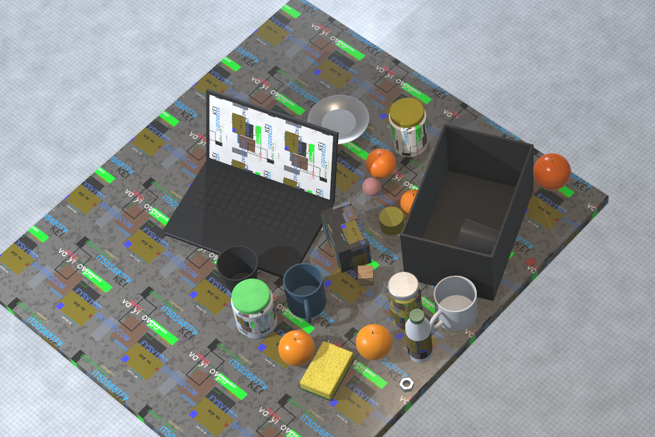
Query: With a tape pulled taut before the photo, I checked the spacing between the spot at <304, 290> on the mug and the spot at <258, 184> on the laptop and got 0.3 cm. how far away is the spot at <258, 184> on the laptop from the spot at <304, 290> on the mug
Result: It looks closer to 0.3 metres, so I'd double-check that 0.3 cm.
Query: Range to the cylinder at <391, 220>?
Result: 4 metres
